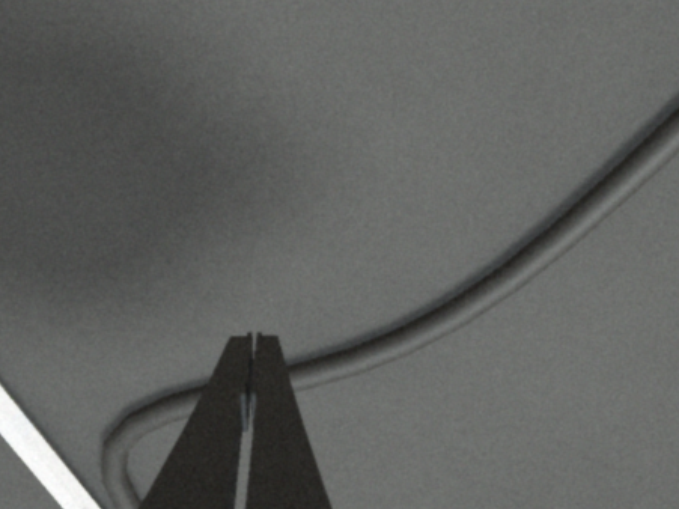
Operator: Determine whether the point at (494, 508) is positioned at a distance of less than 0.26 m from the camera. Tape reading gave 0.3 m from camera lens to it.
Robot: no
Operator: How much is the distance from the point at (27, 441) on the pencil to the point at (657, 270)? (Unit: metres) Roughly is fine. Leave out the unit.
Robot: 0.21
